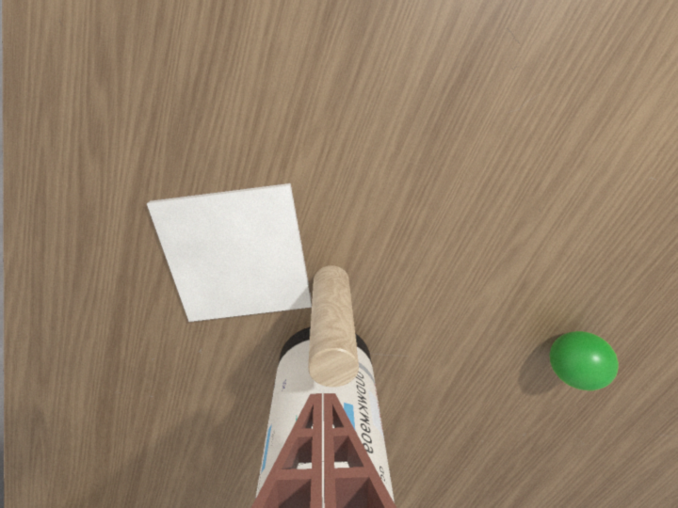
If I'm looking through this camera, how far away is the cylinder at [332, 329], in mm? 178
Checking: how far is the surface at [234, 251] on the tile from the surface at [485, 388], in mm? 220
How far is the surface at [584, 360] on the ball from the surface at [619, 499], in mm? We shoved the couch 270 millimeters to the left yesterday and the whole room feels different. 239
